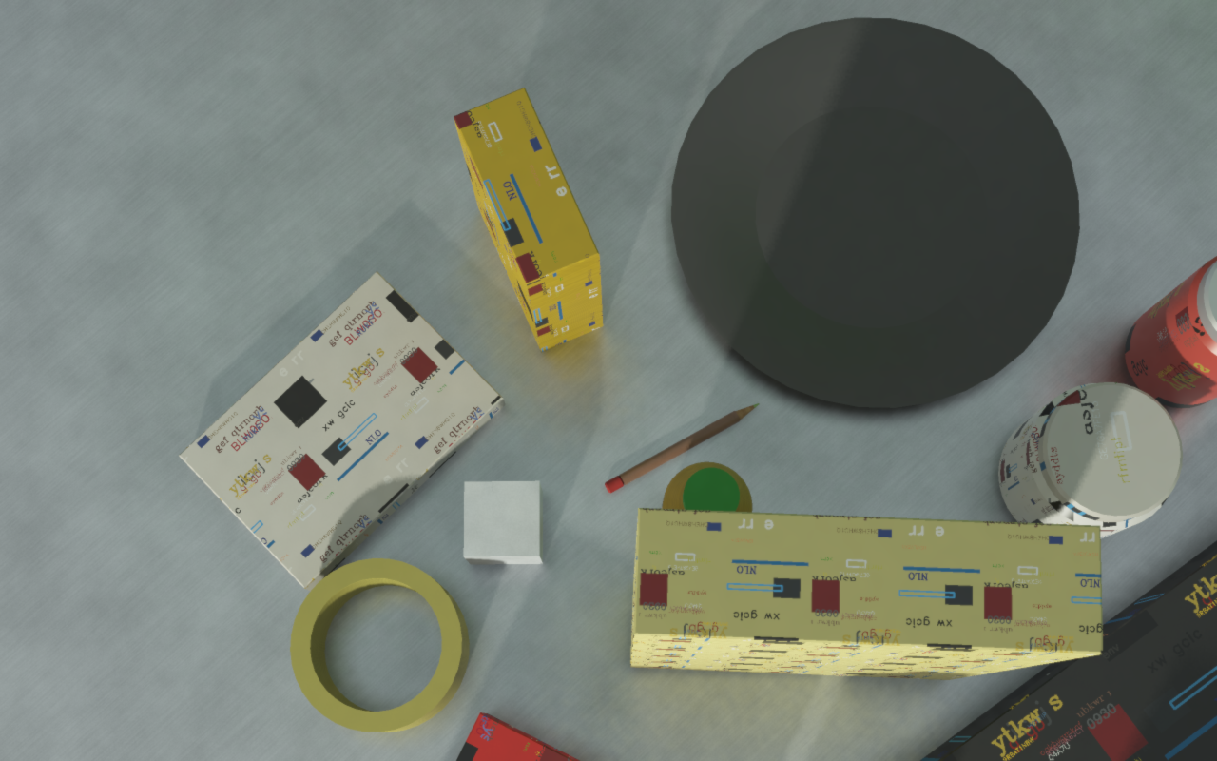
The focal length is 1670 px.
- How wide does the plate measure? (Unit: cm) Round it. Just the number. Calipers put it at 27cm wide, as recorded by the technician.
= 27
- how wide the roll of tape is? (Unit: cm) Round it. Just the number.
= 11
